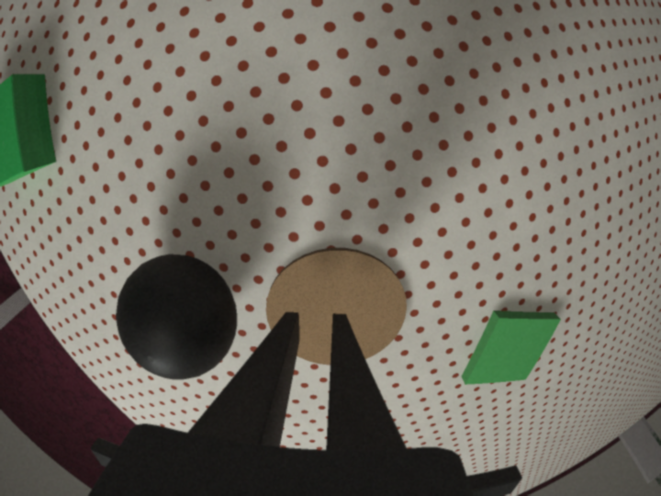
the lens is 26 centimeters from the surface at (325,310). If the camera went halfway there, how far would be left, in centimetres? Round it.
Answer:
13 centimeters
